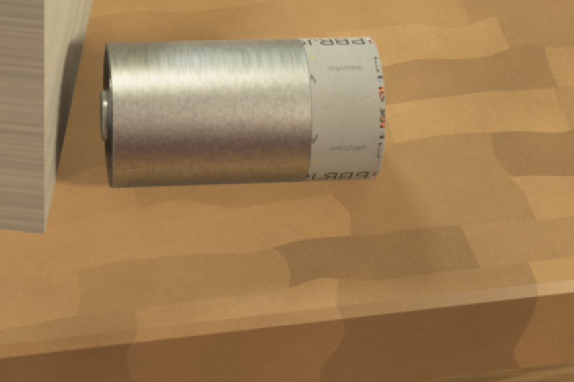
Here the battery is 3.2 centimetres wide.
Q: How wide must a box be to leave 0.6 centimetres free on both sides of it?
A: 4.4 centimetres.
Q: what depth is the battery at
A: 40.4 centimetres.
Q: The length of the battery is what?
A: 6.2 centimetres.
